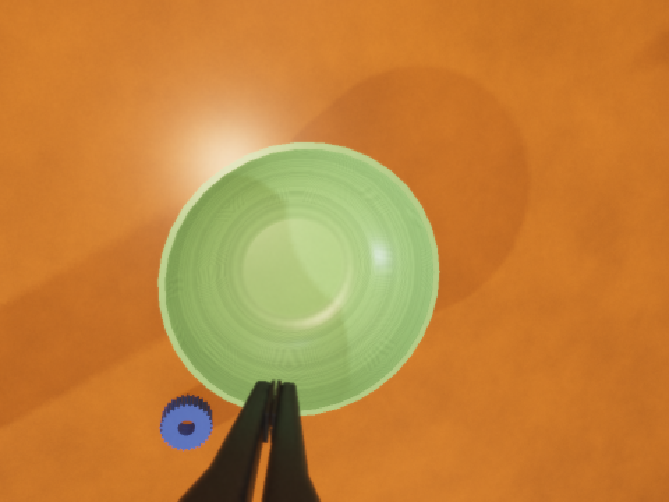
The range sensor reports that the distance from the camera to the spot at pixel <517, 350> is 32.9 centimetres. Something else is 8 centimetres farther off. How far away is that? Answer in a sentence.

That would be 40.9 centimetres.

